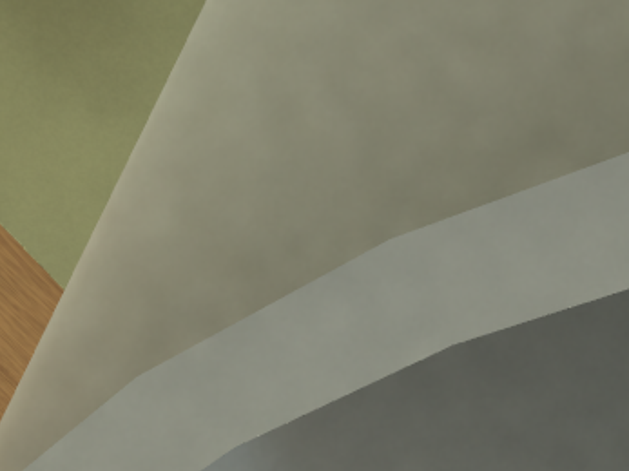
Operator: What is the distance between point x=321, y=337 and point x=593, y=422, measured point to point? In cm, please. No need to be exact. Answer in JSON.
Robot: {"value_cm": 8}
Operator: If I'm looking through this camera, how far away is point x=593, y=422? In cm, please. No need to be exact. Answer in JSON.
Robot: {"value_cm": 8}
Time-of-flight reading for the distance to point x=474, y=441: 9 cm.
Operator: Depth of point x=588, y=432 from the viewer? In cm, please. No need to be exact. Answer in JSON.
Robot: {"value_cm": 9}
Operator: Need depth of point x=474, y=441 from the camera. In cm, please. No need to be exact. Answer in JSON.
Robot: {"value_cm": 9}
